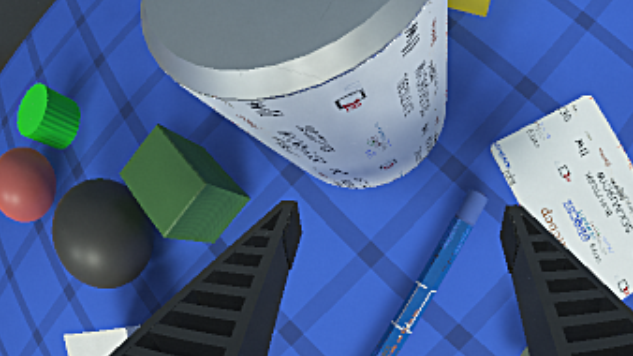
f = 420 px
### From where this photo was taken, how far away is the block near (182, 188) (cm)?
Estimated at 15.4 centimeters.

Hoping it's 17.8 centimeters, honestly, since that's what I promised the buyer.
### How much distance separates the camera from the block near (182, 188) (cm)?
Looks like 15.4 centimeters.

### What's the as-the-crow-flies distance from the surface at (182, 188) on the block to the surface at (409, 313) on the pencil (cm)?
That's roughly 9.7 centimeters.

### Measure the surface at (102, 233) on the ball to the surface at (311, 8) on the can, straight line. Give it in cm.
Roughly 13.5 centimeters in a straight line.

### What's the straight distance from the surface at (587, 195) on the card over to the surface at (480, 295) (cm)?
Roughly 6.1 centimeters in a straight line.

